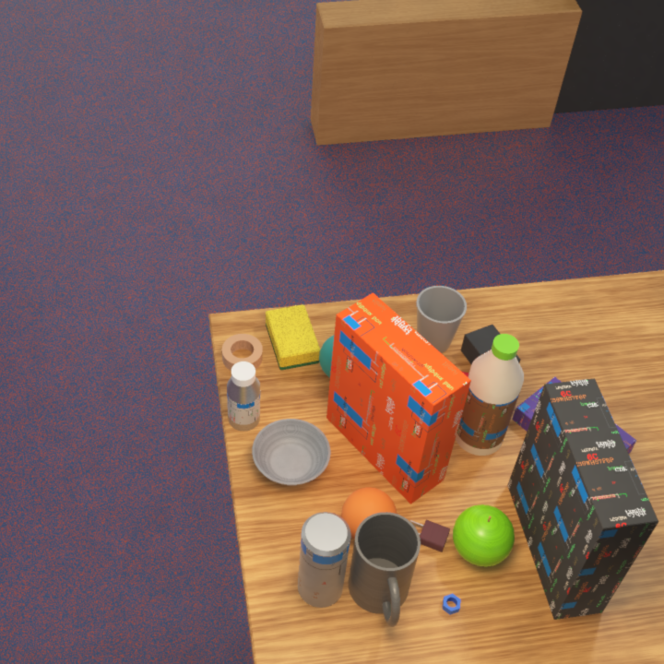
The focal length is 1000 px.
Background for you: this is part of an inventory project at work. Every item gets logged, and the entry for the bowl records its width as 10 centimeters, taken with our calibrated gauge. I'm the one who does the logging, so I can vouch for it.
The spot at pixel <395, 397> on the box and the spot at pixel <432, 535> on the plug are 18.9 centimeters apart.
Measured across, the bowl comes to 10 centimeters.
